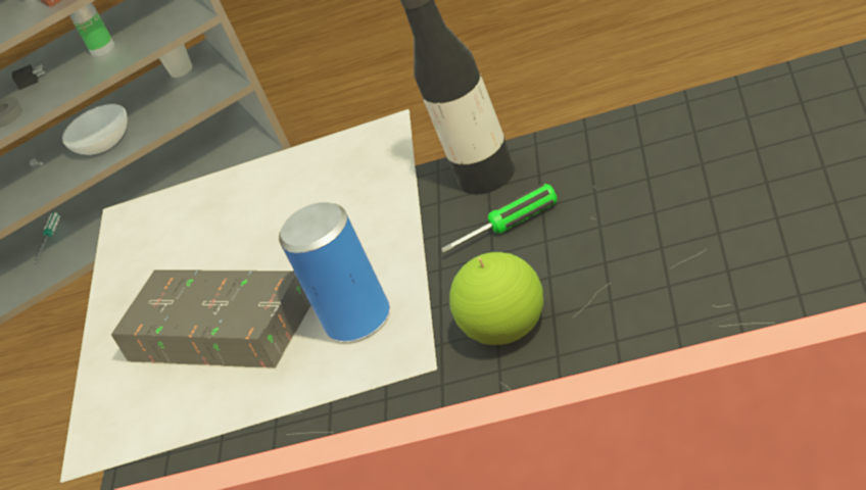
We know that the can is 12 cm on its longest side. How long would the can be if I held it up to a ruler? 12 cm
